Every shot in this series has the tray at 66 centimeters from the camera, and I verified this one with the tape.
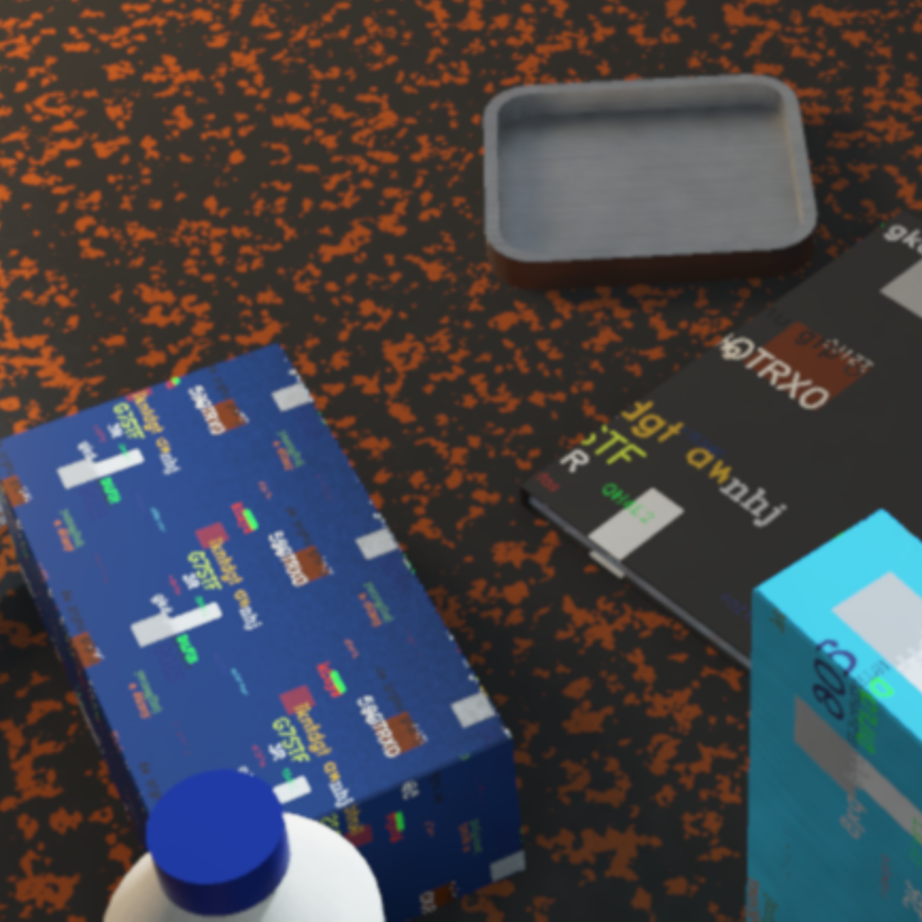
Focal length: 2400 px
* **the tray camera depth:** 66 centimeters
